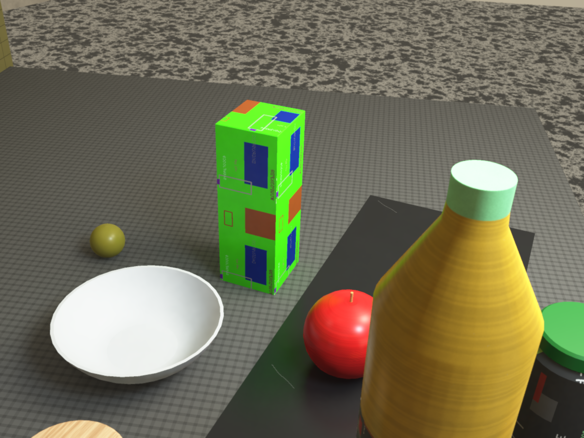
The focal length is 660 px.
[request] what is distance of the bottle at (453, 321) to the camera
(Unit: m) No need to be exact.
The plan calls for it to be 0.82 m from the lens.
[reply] Approximately 0.31 m.
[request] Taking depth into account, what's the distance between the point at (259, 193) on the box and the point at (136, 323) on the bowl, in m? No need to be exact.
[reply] roughly 0.18 m
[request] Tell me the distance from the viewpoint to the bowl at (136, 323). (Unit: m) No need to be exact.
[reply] Somewhere near 0.67 m.
